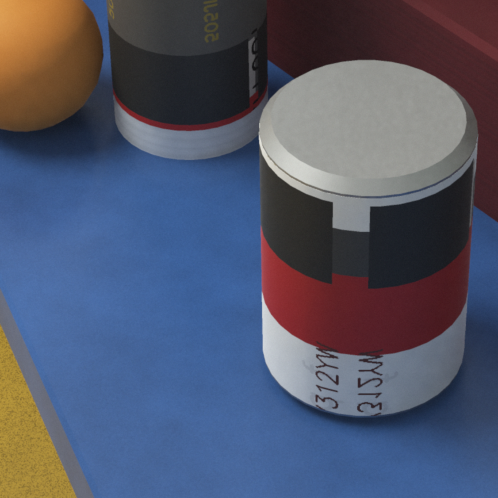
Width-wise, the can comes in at 0.073 metres.
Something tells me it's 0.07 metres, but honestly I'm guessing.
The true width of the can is 0.073 metres.
